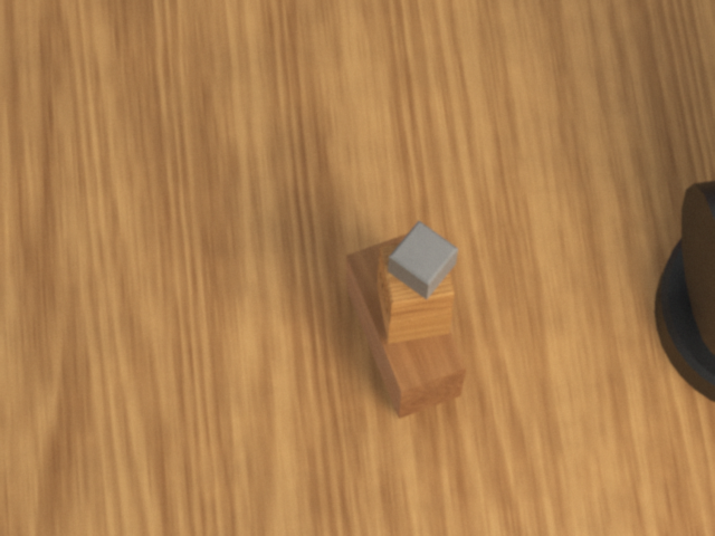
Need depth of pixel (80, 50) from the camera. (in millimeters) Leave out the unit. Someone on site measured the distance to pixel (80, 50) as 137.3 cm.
1373
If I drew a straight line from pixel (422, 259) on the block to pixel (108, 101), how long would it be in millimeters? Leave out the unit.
331
